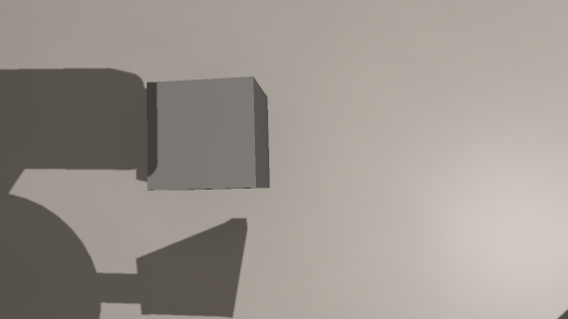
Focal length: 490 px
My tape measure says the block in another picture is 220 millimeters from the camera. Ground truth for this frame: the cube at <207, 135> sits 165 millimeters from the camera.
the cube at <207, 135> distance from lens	165 millimeters
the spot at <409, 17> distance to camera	199 millimeters
